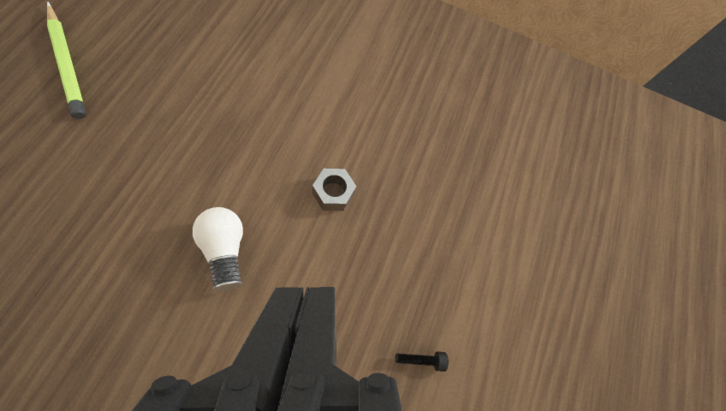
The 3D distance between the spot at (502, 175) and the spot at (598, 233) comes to 8 centimetres.
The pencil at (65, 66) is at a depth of 29 centimetres.
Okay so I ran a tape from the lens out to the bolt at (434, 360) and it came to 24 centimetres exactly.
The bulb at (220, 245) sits 23 centimetres from the camera.
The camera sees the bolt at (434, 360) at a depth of 24 centimetres.
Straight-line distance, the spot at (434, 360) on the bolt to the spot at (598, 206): 17 centimetres.
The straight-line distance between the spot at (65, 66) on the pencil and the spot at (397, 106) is 23 centimetres.
